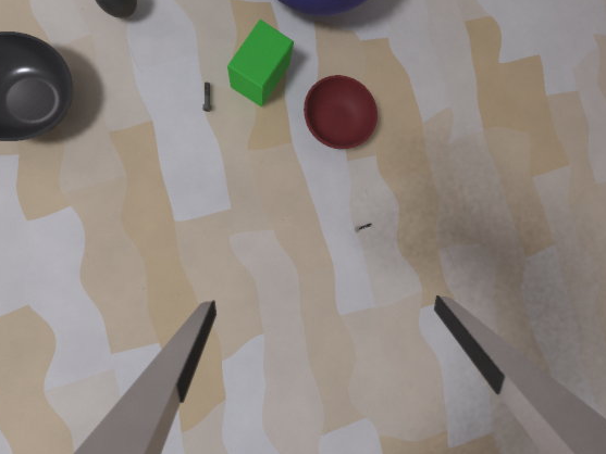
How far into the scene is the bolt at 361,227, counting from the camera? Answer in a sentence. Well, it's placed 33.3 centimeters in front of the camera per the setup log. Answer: The depth of the bolt at 361,227 is 33.3 centimeters.
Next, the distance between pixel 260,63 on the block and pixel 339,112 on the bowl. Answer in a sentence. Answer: A string stretched from pixel 260,63 on the block to pixel 339,112 on the bowl would measure 10.4 centimeters.
